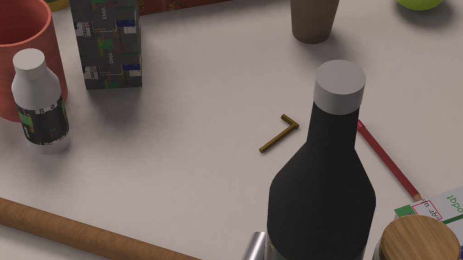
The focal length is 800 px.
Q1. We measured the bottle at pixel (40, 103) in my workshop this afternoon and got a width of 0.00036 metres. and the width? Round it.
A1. About 0.05 metres, going by the photo. Is 0.00036 metres a typo?

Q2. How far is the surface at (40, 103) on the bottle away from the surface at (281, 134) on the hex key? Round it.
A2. 0.25 metres

